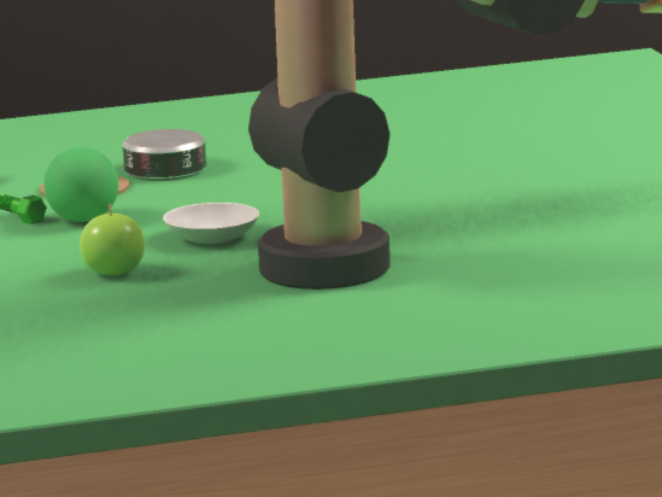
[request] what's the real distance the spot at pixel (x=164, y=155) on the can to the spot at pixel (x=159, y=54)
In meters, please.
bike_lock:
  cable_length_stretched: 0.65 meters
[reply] 3.14 meters
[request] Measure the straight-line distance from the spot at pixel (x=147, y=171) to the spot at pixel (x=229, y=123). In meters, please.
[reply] 0.24 meters
